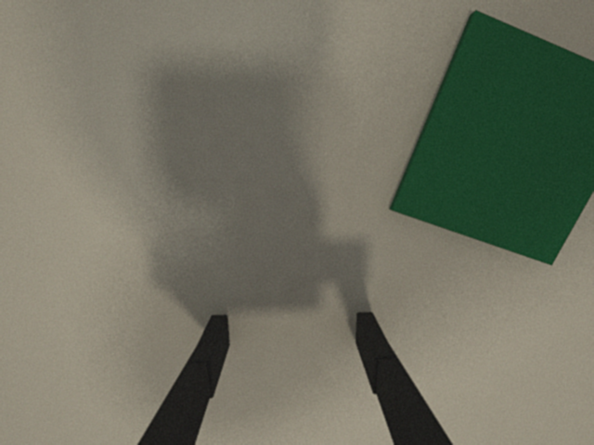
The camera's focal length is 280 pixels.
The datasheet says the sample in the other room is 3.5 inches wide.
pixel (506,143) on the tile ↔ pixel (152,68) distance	5 inches
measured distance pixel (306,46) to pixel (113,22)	3 inches
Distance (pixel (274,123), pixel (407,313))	4 inches
